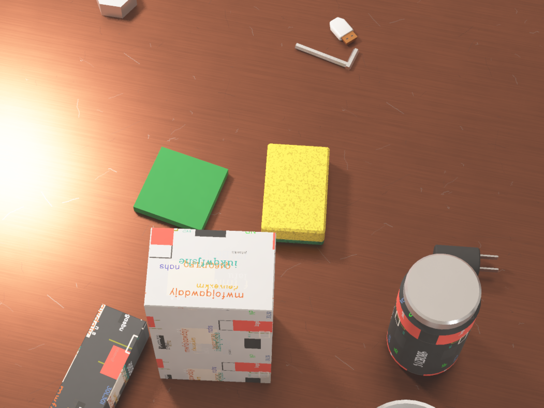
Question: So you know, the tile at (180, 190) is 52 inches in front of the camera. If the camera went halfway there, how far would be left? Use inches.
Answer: 26 inches

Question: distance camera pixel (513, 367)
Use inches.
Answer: 49.2 inches

